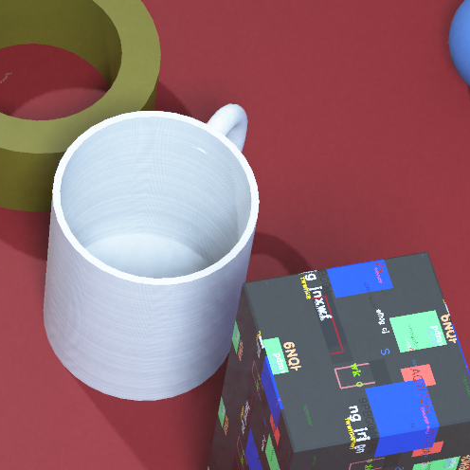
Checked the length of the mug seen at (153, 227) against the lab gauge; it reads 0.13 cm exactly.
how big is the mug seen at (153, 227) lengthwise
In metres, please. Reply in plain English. Roughly 0.13 metres. The 0.13 cm figure must have the wrong number or unit.
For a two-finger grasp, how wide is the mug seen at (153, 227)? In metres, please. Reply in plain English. It's about 0.08 metres across.
